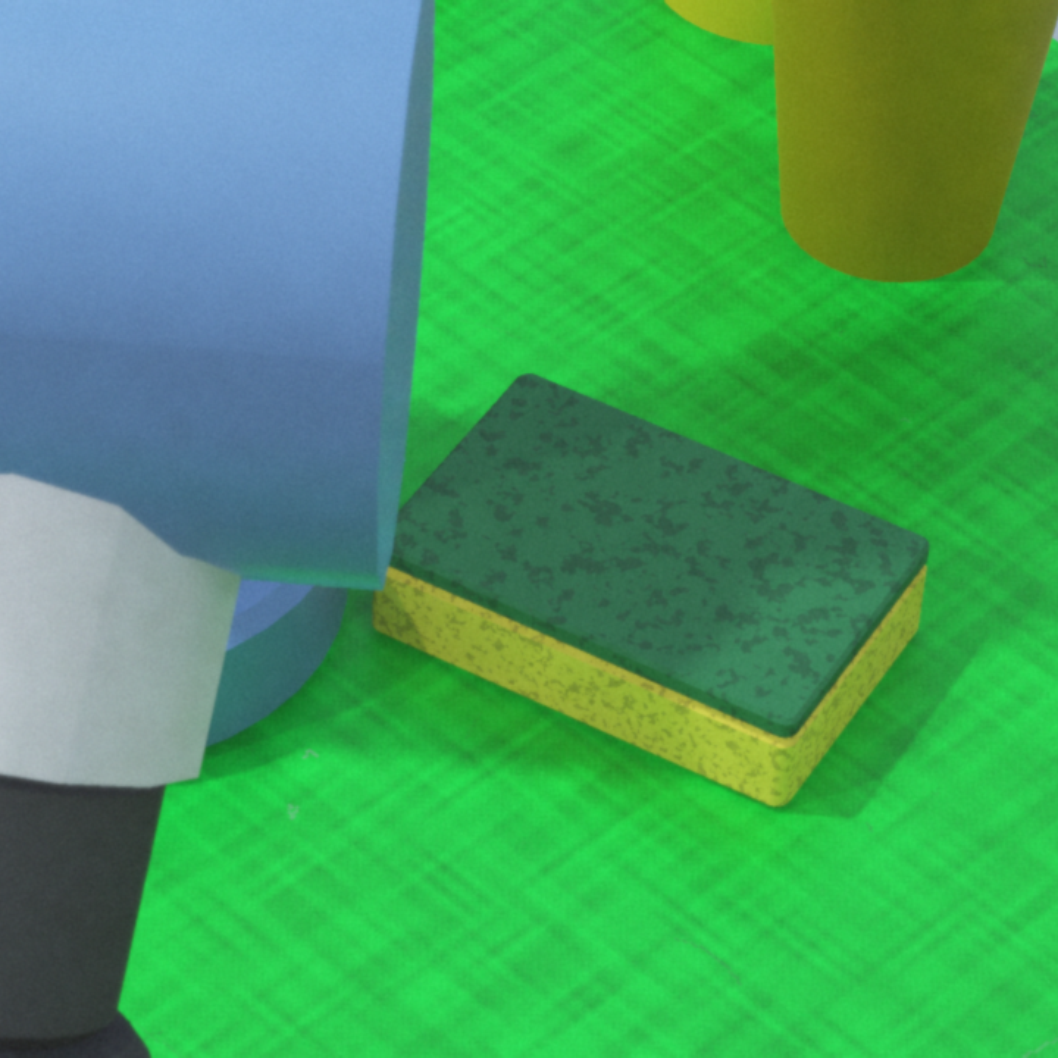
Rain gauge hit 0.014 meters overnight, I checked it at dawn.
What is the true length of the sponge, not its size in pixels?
Around 0.109 meters, longest side.

